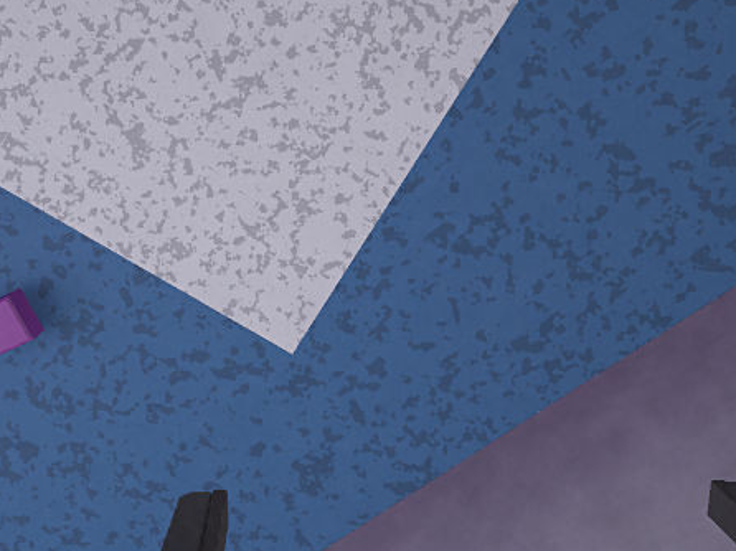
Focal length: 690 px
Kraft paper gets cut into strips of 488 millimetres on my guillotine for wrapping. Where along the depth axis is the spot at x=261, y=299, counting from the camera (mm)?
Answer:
379 millimetres
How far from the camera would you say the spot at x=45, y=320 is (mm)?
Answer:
376 millimetres
